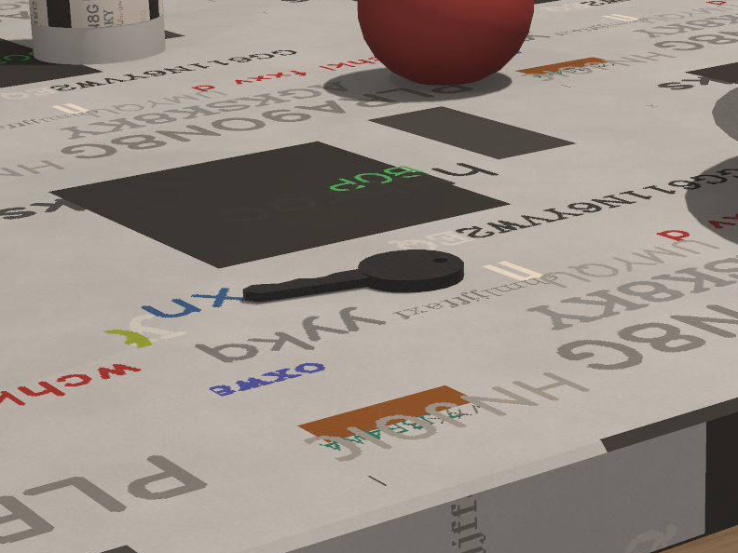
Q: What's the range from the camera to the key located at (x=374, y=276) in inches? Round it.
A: approx. 21 in
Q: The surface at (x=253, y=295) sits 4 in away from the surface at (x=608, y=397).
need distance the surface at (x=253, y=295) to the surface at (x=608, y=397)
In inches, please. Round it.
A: 4 in
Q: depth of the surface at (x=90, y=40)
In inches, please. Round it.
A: approx. 30 in
